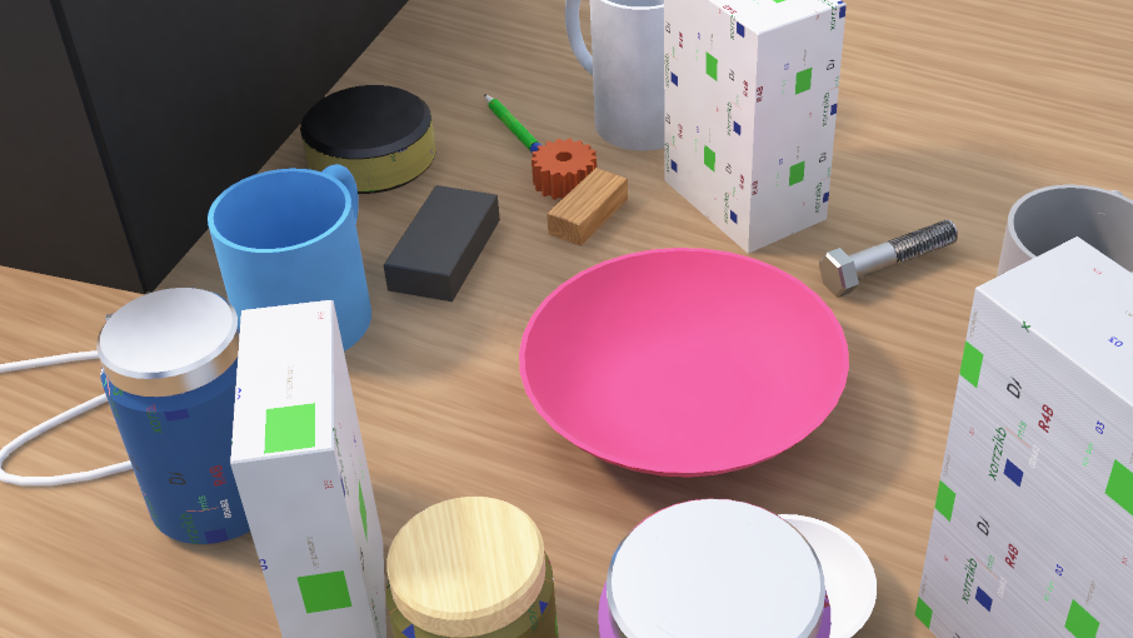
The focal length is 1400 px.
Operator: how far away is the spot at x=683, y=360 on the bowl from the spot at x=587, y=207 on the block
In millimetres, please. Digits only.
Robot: 140
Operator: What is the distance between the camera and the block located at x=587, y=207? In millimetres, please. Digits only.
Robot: 873
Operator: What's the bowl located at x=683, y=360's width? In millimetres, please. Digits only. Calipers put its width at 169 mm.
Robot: 169
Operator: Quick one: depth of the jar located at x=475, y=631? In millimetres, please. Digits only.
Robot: 515
